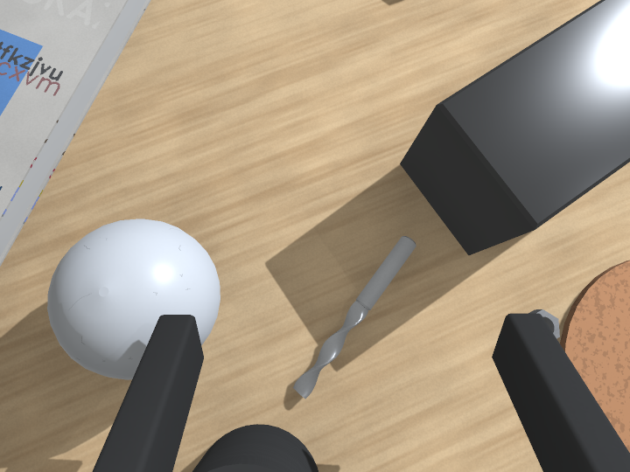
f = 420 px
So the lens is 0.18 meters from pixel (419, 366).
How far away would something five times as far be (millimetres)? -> 900 mm
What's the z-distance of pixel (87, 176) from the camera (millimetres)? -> about 193 mm
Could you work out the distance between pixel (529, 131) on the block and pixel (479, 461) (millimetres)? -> about 133 mm
